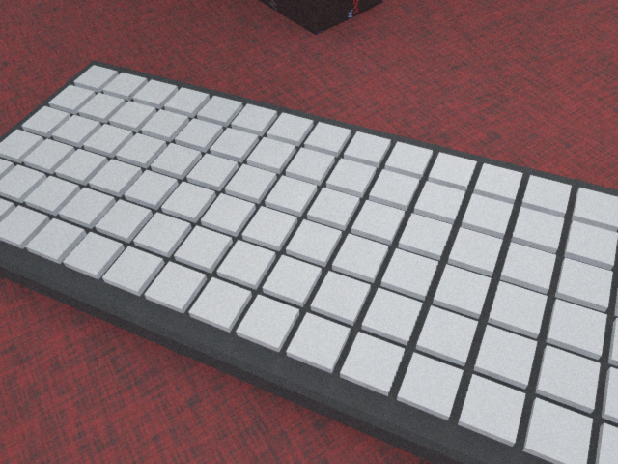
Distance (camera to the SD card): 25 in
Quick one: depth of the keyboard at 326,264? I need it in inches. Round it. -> It's 8 in away.
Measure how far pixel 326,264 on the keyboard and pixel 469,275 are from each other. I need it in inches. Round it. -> Looks like 2 in.
